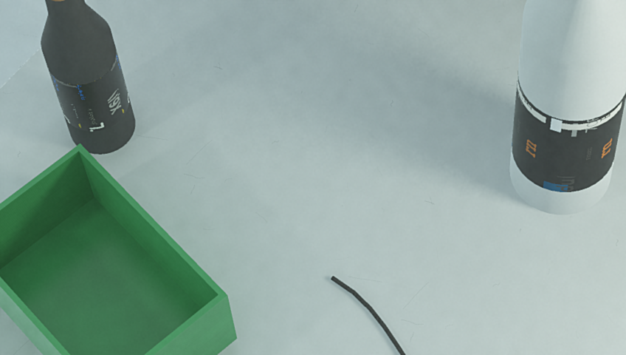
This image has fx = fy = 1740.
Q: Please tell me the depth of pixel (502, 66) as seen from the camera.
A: Pixel (502, 66) is at a depth of 5.2 ft.
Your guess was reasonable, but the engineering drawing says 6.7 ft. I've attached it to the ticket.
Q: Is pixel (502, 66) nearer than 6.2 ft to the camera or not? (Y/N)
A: N
